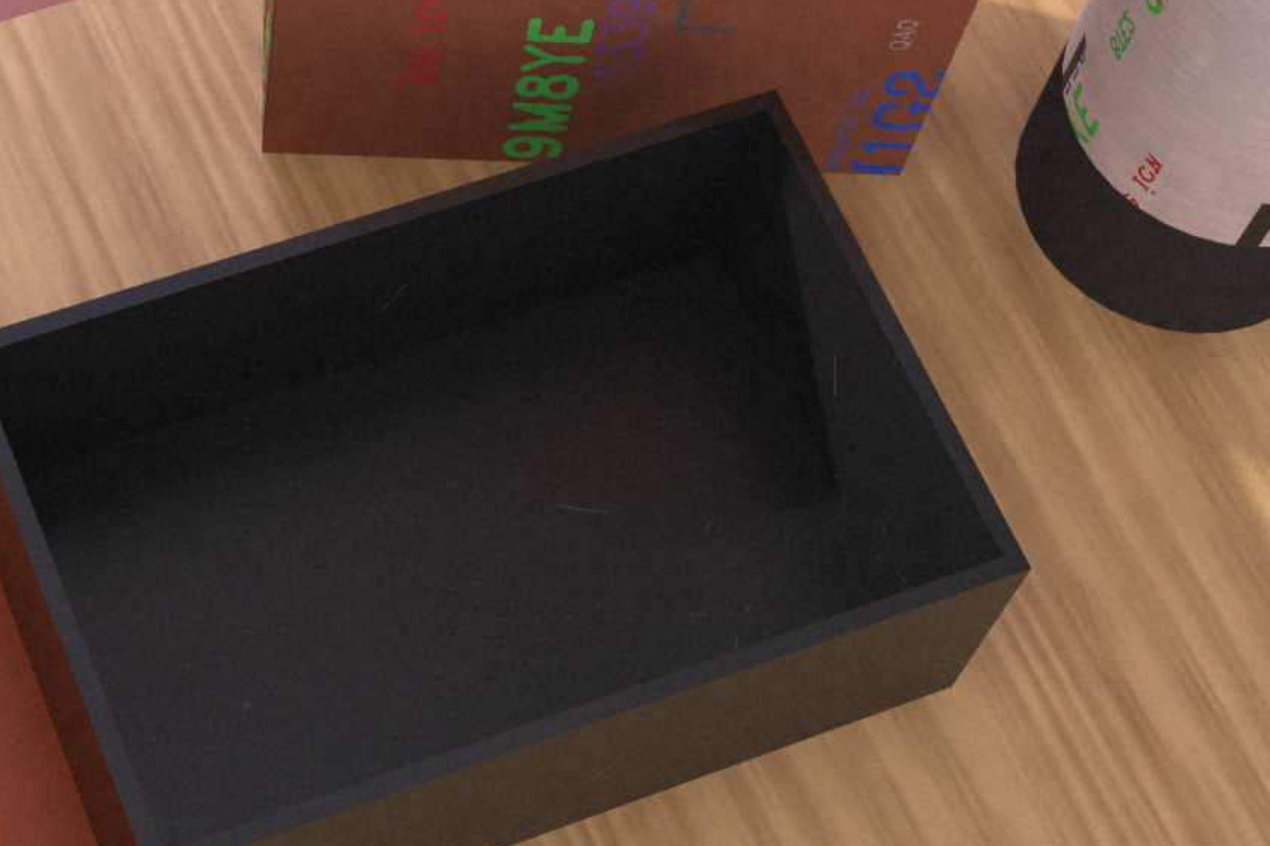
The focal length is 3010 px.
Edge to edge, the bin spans 13 centimetres.
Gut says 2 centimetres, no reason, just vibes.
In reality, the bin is 13 centimetres wide.
